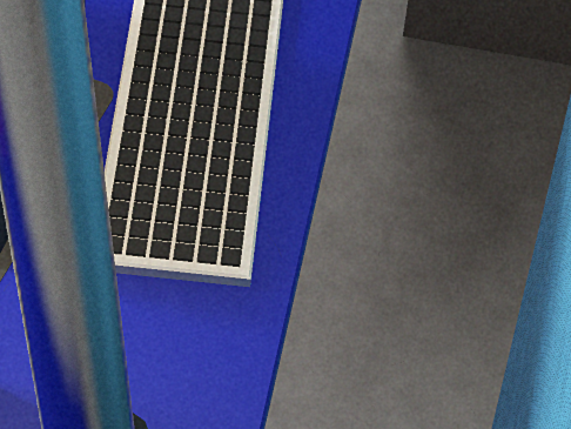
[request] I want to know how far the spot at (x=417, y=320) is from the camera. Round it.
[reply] 2.8 meters
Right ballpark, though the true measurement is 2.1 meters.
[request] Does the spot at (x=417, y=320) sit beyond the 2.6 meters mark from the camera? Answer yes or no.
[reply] No
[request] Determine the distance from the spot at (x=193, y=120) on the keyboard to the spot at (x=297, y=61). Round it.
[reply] 0.1 meters
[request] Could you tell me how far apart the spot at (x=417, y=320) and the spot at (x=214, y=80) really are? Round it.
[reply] 0.7 meters
